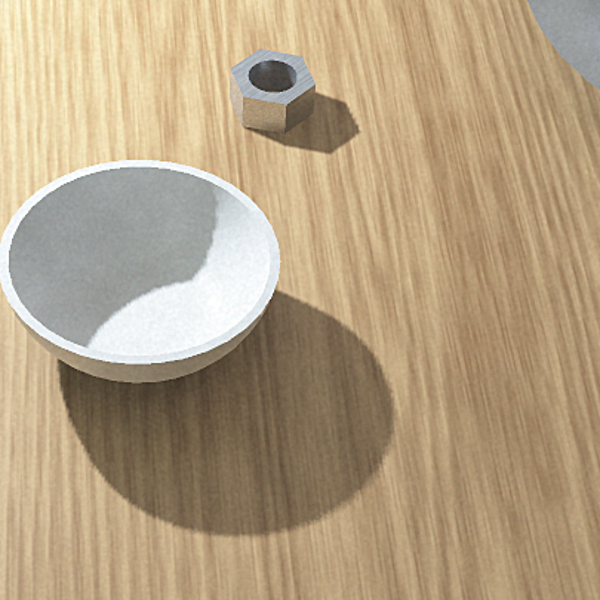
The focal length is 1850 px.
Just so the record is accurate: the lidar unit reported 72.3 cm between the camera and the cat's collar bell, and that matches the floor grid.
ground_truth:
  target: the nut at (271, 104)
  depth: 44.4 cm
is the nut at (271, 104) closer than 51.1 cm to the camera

Yep

